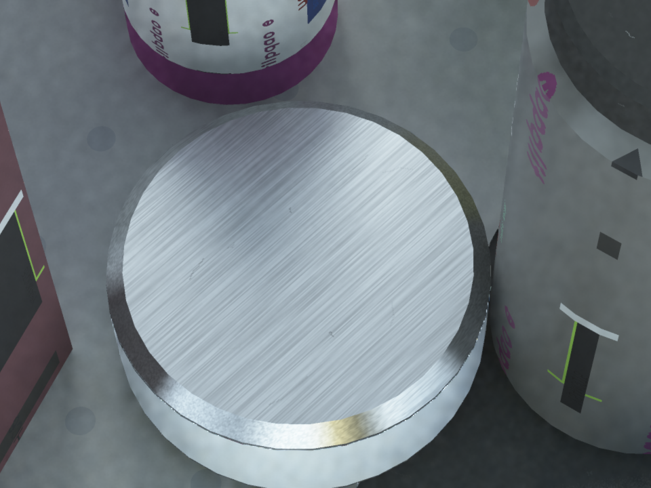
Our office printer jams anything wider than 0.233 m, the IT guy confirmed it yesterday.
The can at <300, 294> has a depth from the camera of 0.484 m.
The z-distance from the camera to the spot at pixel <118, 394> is 0.512 m.
